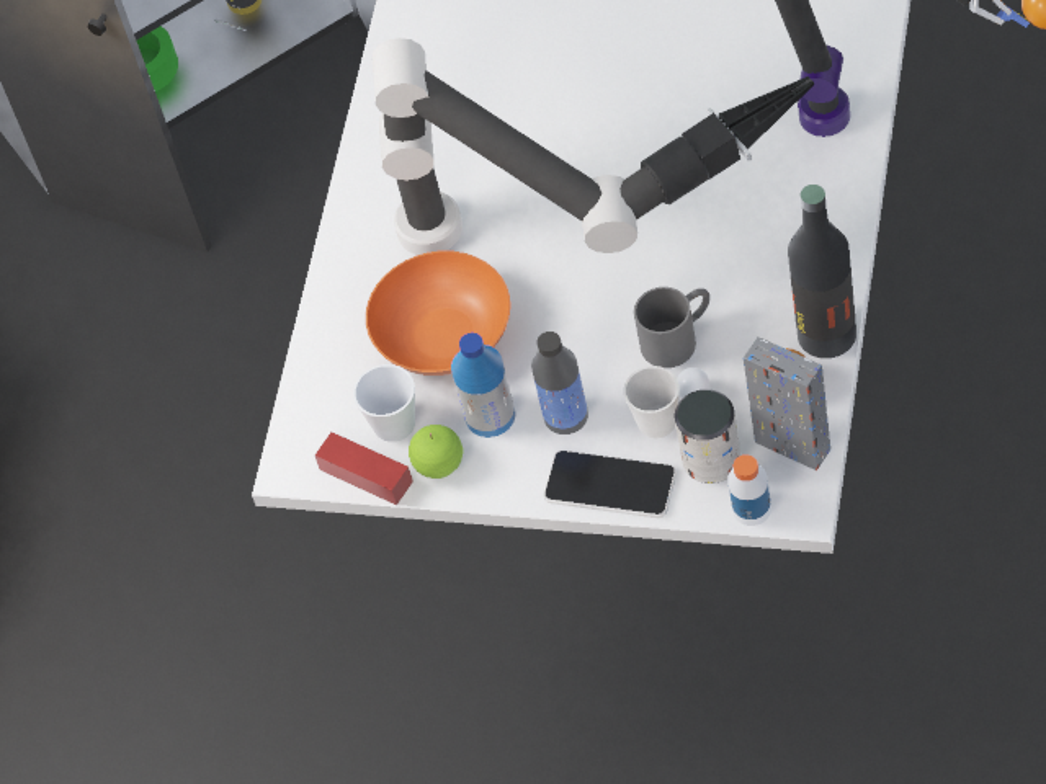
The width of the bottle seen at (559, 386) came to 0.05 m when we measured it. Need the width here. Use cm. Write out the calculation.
Physical size ≈ 5.0 cm, as given
So the width is 5.0 cm.
